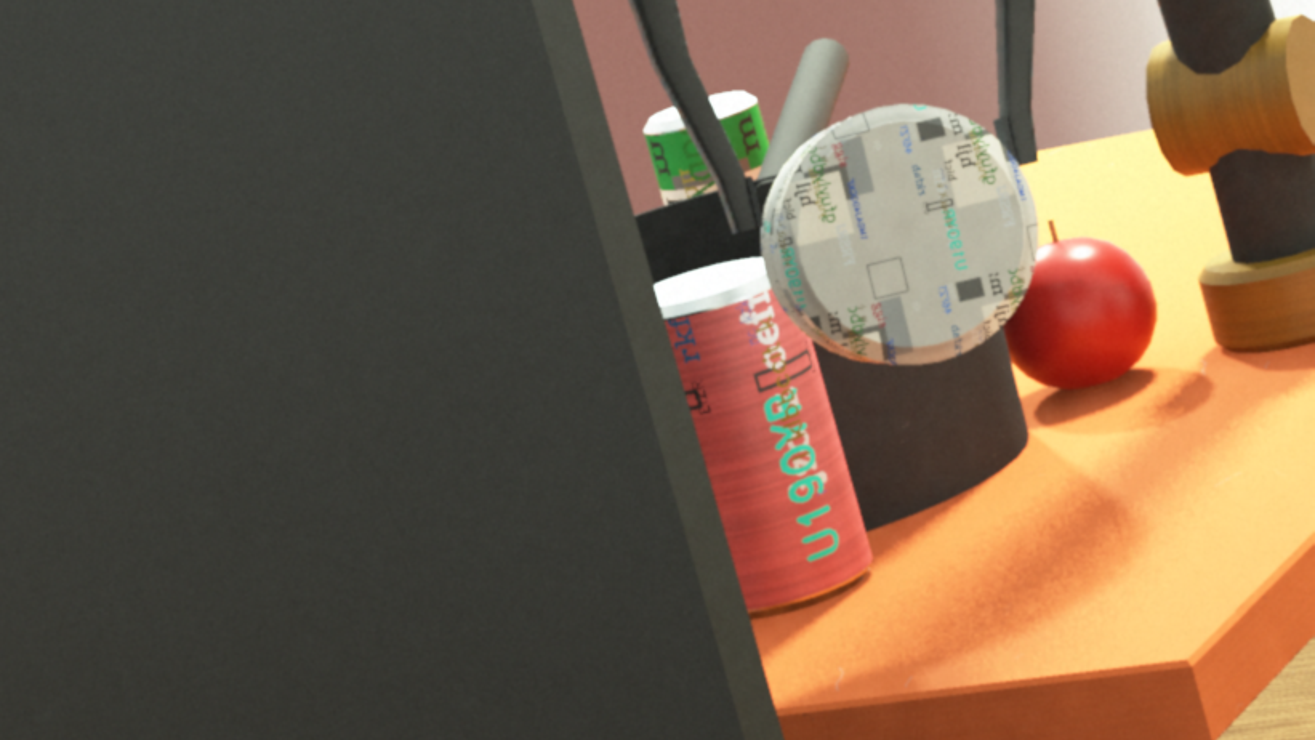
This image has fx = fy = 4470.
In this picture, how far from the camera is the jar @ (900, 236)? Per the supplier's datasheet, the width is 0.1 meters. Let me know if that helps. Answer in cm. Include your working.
Actual size = 10.0 cm (your figure)
Edges: (761, 234), (1038, 234)
Size in pixels = 1038 - 761 = 277 px
Depth = focal length * actual size / size in pixels = 4470 * 10.0 / 277 = 161.4 cm
